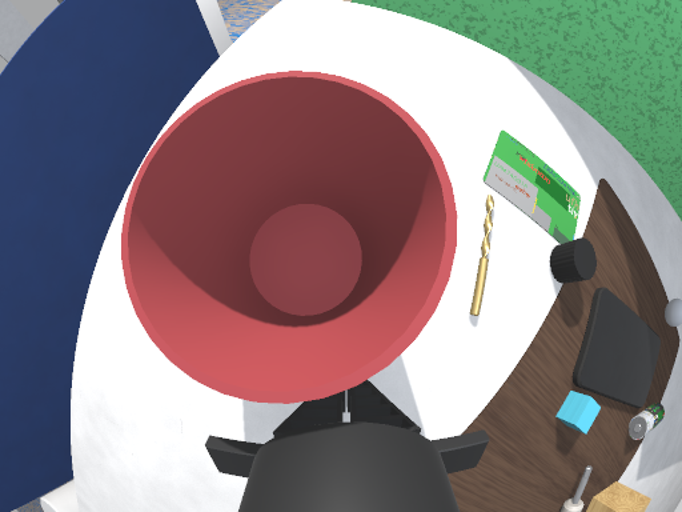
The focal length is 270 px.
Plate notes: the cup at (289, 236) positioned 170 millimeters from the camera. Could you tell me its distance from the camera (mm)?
170
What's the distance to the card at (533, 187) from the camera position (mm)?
185
